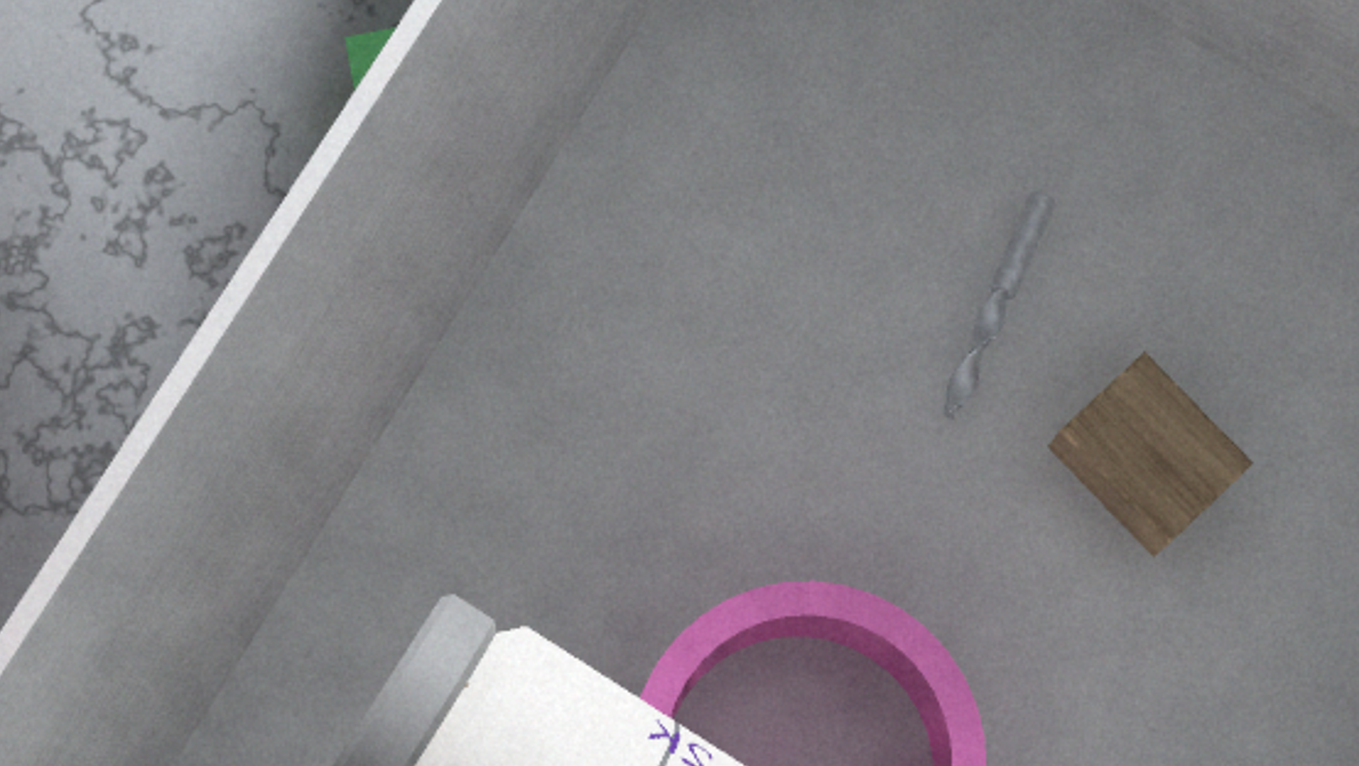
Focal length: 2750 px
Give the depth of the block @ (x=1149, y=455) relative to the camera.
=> 0.768 m
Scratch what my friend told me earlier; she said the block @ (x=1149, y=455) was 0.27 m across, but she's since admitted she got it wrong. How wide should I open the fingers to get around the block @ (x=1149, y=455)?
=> 0.042 m
